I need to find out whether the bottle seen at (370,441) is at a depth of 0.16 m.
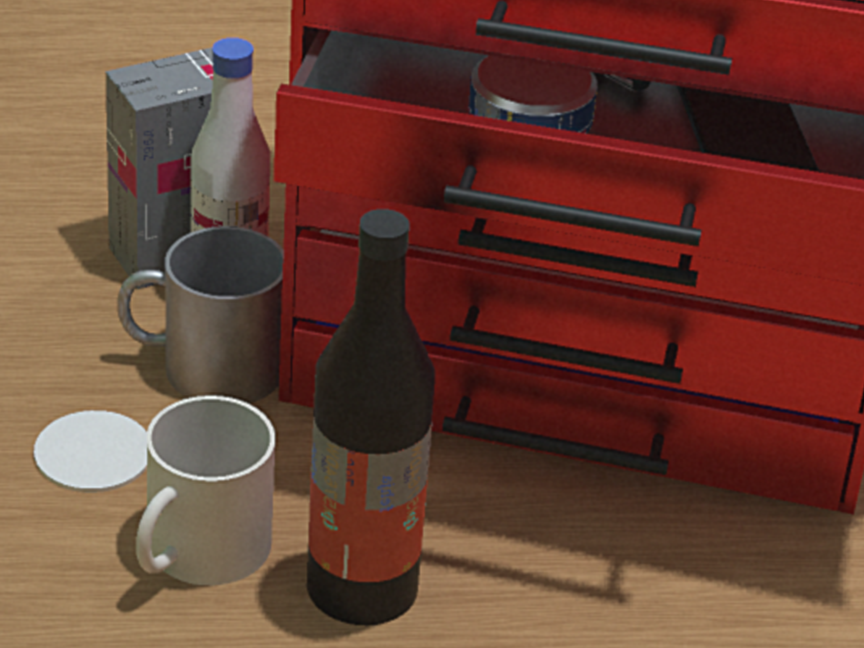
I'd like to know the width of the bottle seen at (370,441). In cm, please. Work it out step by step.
Depth ≈ 145.4 cm
Edges: (313, 414), (431, 419)
Apparent size = √((431 - 313)² + (419 - 414)²) = 118 px
Focal length ≈ 2310 px
Physical size = depth × apparent size / focal length = 145.4 × 118 / 2310 = 7.4 cm
